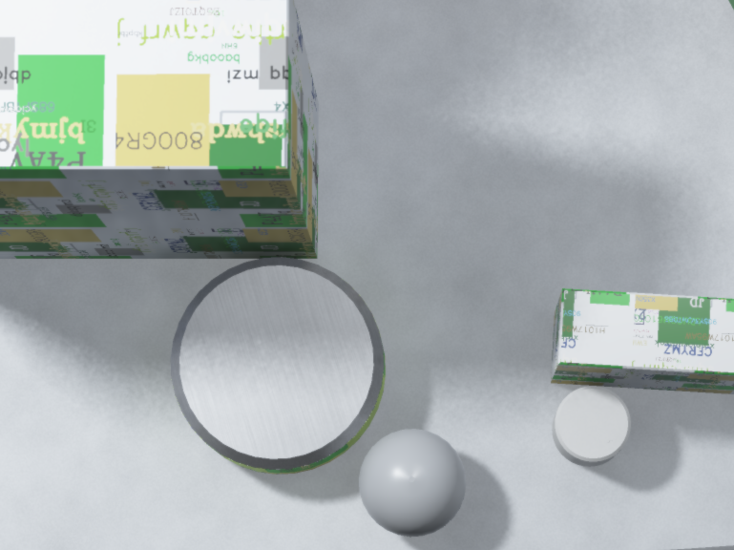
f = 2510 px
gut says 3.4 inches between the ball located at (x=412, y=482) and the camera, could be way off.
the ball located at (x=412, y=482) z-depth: 38.4 inches.
